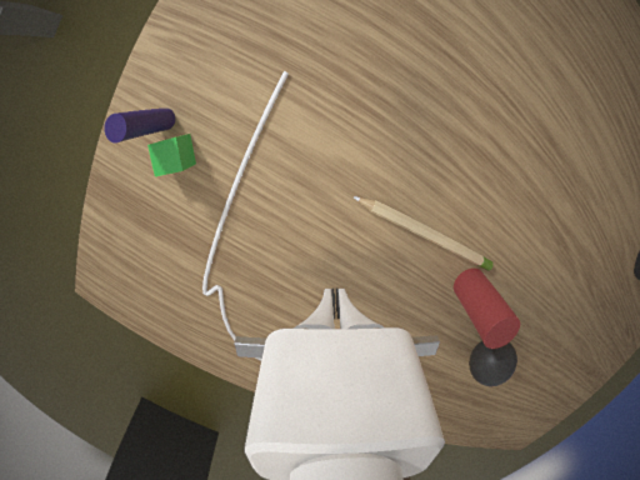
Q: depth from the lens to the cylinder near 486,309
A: 19.8 centimeters
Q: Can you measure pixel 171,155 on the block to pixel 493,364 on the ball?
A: 34 centimeters
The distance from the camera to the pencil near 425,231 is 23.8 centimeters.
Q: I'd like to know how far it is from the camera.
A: 23.8 centimeters
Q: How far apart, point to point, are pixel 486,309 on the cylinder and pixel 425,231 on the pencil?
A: 8.6 centimeters
